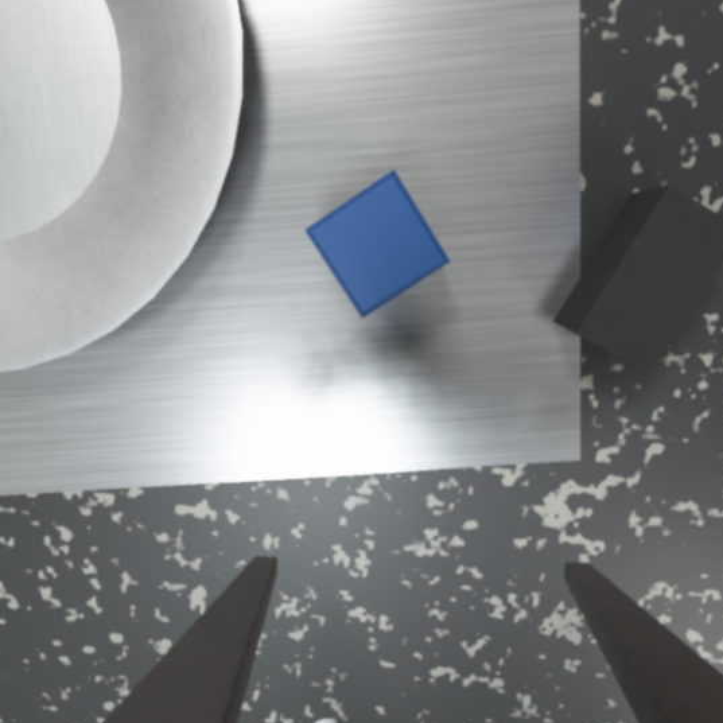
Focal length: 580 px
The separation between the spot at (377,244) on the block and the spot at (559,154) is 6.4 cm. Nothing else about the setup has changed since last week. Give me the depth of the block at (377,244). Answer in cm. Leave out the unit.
14.6

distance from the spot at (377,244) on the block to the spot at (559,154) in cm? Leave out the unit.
6.4

